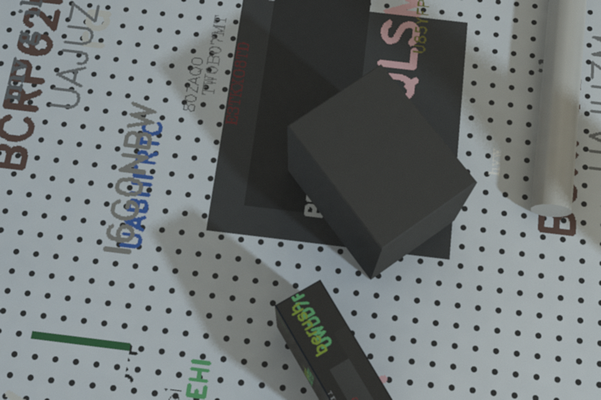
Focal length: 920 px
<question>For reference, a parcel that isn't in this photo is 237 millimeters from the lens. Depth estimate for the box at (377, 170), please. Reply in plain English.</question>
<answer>I'd estimate 508 millimeters.</answer>
